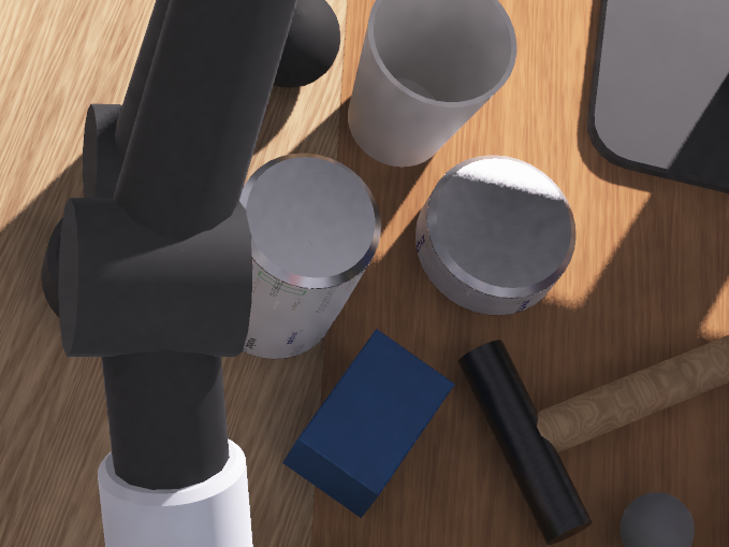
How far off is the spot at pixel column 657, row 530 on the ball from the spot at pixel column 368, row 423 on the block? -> About 0.163 m
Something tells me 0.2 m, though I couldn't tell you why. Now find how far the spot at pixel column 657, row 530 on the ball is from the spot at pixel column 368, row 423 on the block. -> About 0.163 m
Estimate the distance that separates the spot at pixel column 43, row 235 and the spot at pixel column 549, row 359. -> About 0.284 m
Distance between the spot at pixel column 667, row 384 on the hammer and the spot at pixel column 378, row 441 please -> About 0.174 m
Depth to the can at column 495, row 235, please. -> About 1.359 m
